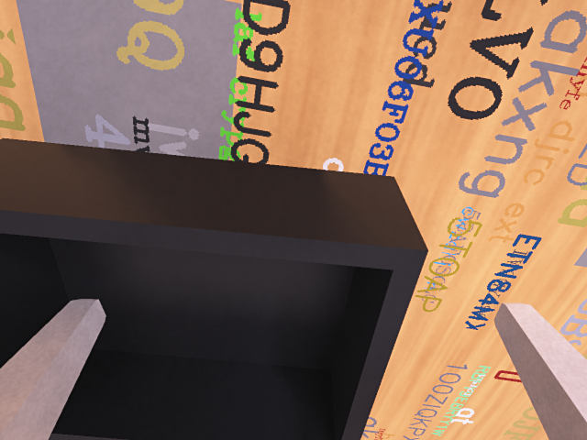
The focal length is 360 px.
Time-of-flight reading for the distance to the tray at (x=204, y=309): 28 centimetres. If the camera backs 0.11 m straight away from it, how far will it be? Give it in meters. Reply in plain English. It works out to 0.39 m.
